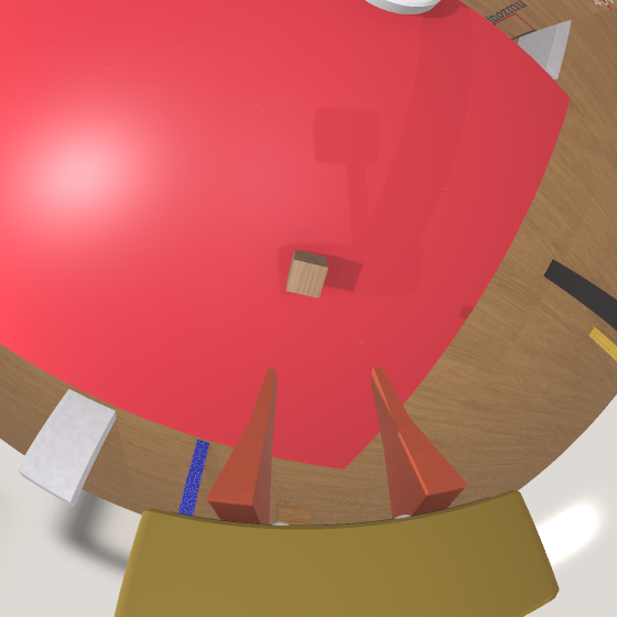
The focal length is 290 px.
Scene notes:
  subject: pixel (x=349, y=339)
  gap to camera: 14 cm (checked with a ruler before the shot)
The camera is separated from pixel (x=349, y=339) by 14 cm.
